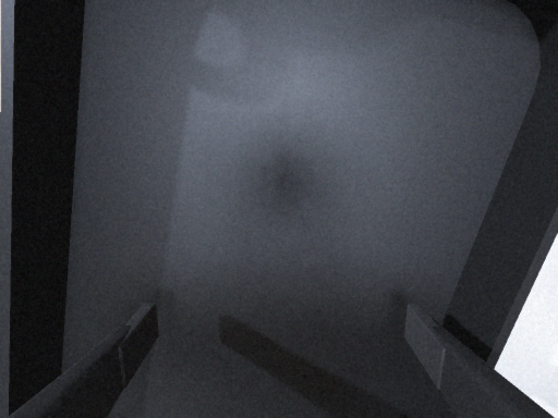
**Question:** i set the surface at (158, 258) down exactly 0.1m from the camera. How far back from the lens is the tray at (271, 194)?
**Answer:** 0.094m.

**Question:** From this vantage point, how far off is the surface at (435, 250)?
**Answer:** 0.097m.

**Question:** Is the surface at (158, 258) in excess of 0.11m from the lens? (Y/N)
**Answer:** N.

